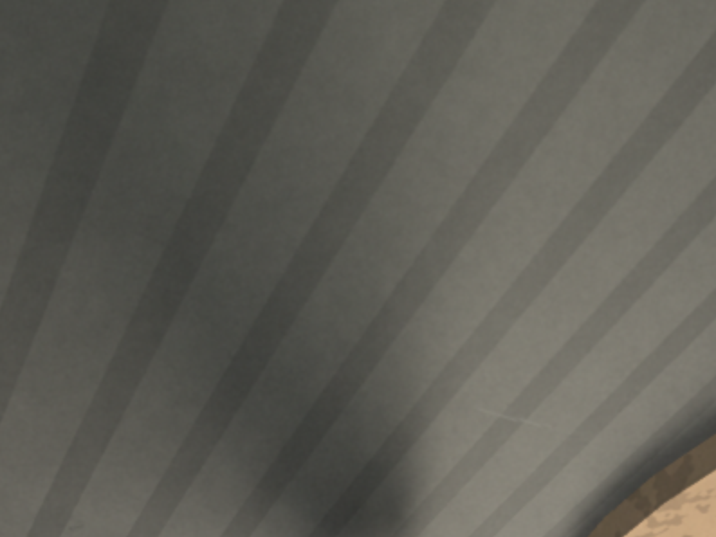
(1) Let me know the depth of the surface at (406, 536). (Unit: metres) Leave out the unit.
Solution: 0.095
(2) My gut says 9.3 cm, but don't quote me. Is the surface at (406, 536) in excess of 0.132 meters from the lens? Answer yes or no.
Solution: No
